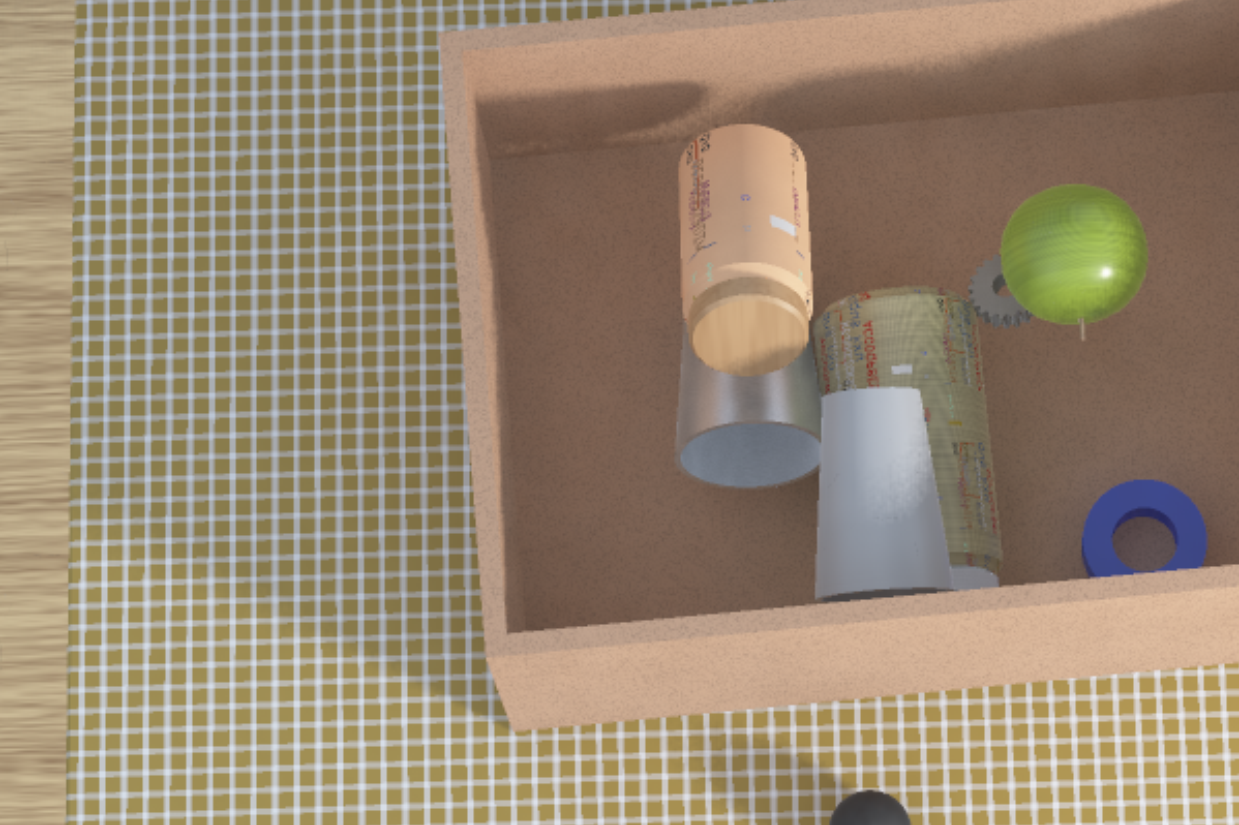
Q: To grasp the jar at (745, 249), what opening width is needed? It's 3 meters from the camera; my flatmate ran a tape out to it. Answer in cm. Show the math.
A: Depth ≈ 300.0 cm (as stated)
Edges: (682, 253), (810, 246)
Apparent span = √((810 - 682)² + (253 - 246)²) = 128 px
Focal length ≈ 5000 px
Real span = depth · apparent span / focal length = 300.0 · 128 / 5000 = 7.7 cm
